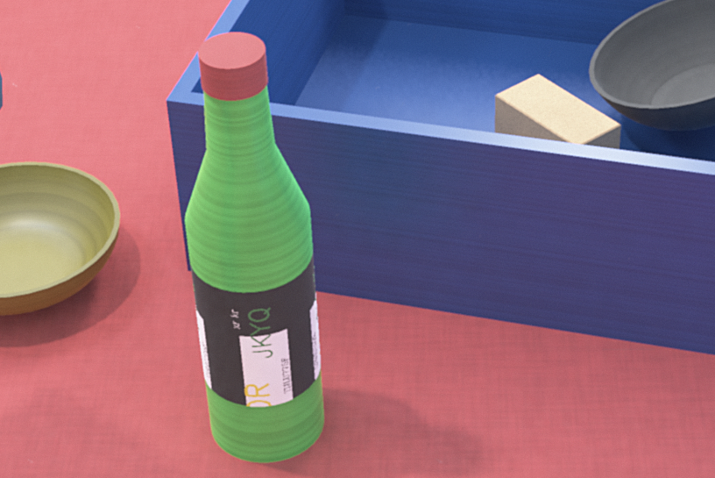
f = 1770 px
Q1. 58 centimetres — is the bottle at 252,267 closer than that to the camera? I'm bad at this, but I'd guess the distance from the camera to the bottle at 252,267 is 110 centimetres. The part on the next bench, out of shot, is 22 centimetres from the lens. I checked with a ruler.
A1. no

